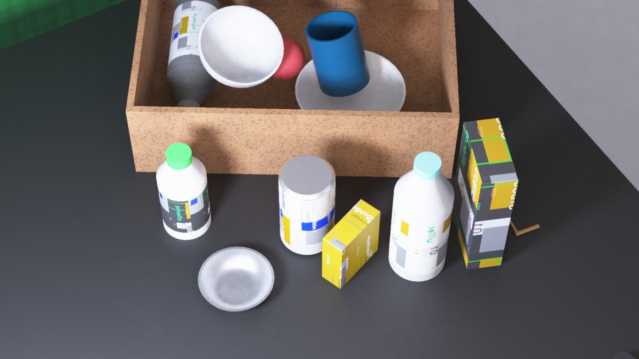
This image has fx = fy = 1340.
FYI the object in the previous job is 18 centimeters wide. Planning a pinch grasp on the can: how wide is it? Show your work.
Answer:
Distance ≈ 156.6 cm
Opposite edges: (279, 204), (334, 204)
Apparent span = 334 - 279 = 55 px
True span = distance * apparent span / focal length = 156.6 * 55 / 1340 = 6.4 cm
